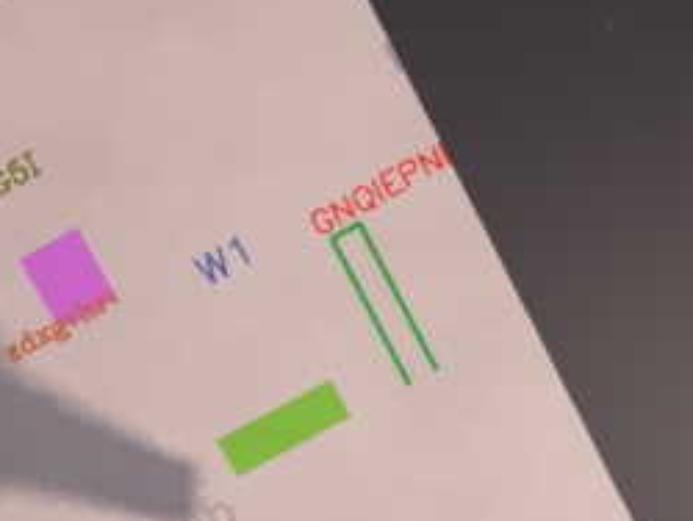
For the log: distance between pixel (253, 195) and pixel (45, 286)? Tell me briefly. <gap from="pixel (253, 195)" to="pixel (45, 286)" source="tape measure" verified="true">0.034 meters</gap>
0.034 meters
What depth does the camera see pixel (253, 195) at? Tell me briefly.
0.147 meters.
